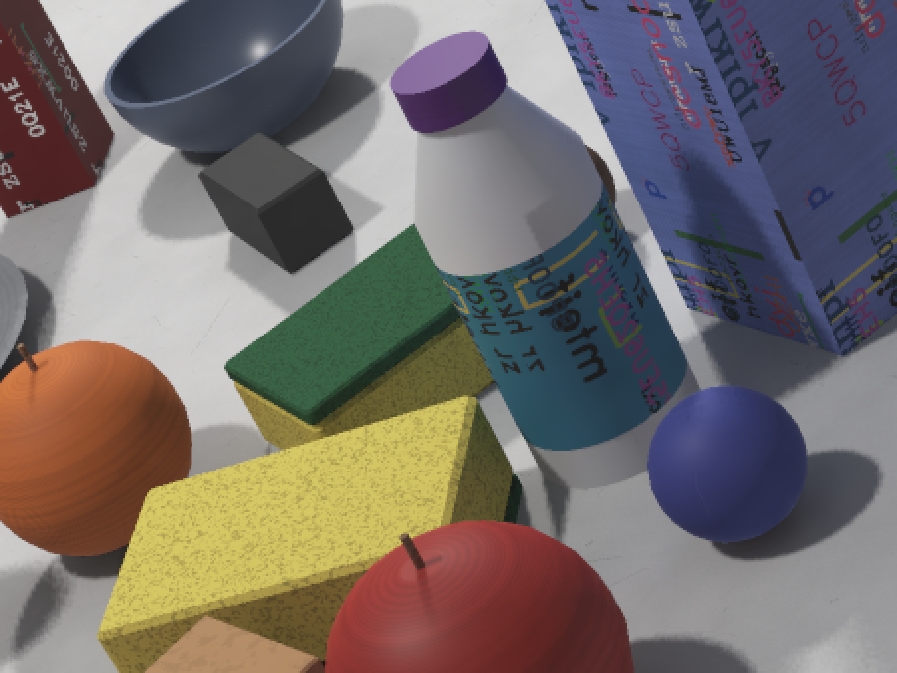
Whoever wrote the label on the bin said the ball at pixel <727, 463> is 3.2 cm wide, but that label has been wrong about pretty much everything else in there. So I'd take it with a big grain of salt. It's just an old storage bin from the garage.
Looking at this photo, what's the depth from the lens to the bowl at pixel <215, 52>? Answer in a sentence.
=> It's 120.5 cm away.
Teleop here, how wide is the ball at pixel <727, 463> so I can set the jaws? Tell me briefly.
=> 4.2 cm
